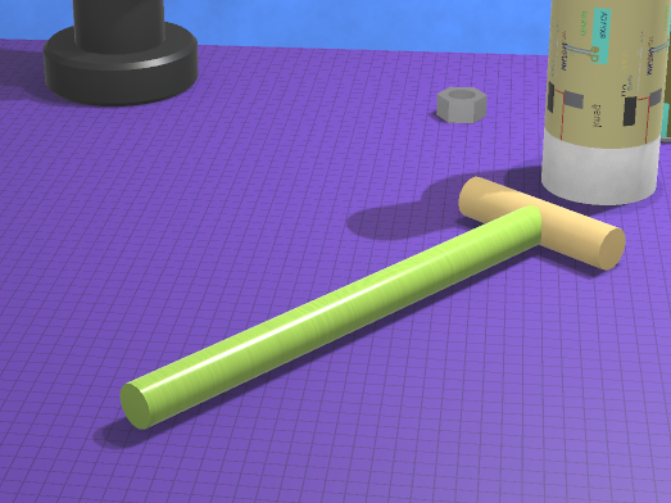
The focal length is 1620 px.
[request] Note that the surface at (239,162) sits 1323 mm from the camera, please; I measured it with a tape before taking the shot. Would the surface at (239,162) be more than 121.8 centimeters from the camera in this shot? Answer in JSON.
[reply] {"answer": true}
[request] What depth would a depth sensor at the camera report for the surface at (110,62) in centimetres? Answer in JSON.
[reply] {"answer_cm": 142.6}
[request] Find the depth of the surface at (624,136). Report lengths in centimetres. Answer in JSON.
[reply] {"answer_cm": 122.4}
